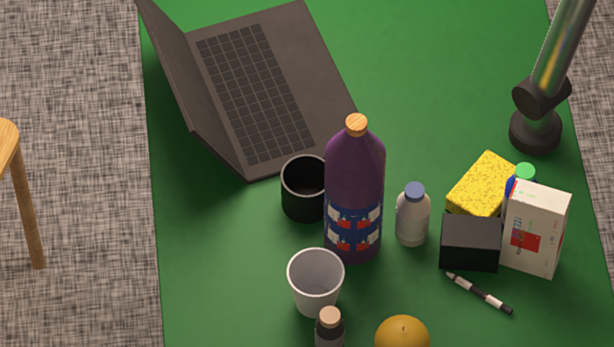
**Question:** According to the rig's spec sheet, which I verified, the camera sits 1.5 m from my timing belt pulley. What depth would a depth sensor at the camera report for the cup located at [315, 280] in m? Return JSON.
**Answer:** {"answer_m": 2.86}

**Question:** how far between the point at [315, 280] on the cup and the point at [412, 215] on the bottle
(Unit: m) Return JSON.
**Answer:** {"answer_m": 0.18}

